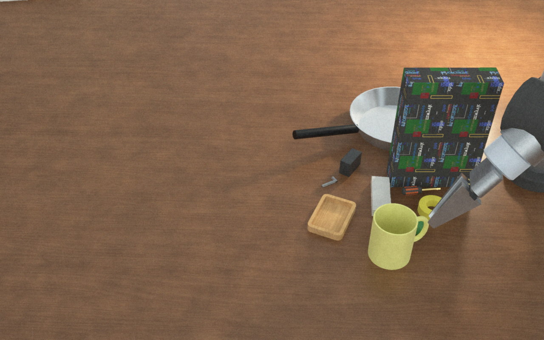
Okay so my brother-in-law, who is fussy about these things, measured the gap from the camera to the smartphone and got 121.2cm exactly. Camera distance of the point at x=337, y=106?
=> I'd estimate 166.5cm.
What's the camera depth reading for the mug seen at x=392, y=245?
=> Roughly 120.4cm.
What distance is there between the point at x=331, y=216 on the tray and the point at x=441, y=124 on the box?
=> The distance is about 30.4cm.
